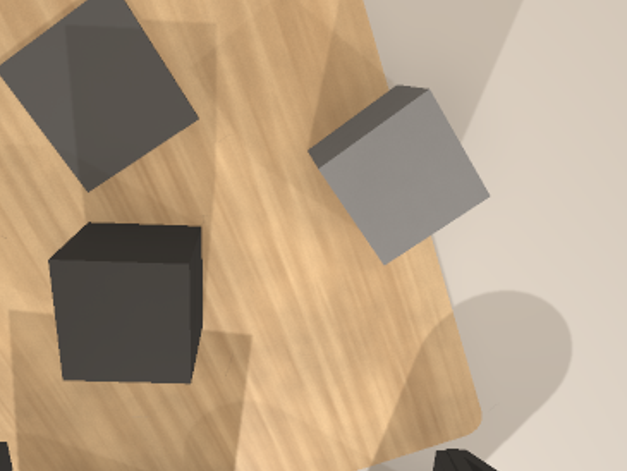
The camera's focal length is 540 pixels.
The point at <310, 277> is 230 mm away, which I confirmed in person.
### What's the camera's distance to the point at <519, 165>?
Roughly 227 mm.

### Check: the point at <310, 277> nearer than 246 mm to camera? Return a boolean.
True

